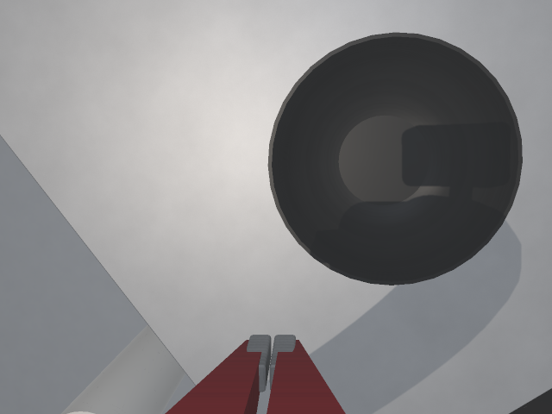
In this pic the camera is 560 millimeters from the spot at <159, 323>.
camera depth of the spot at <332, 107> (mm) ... 482
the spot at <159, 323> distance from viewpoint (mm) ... 560
